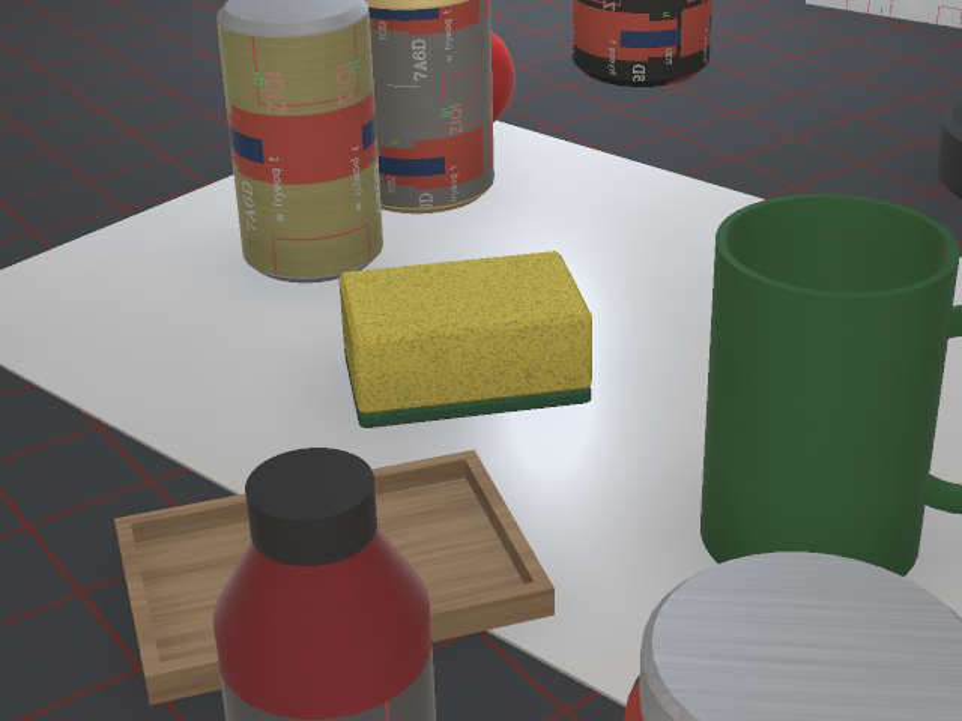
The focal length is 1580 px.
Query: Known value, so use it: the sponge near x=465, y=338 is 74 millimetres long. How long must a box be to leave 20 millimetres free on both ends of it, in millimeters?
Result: 114 millimetres.
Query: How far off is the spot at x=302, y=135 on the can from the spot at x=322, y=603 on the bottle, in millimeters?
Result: 275 millimetres.
